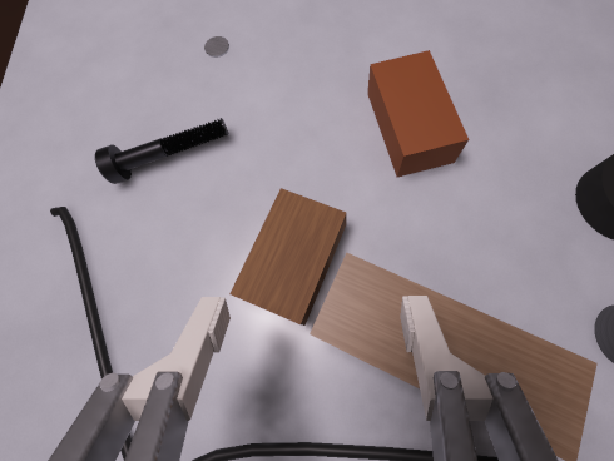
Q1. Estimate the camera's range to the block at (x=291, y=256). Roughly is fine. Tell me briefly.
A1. Roughly 19 cm.

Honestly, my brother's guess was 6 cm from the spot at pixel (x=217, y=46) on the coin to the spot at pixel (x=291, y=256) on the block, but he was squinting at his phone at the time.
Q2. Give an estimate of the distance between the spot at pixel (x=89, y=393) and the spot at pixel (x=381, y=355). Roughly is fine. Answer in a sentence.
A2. I'd say 16 cm.

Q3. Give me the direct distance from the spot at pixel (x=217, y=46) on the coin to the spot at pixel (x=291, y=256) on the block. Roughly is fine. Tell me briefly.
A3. About 17 cm, straight-line.

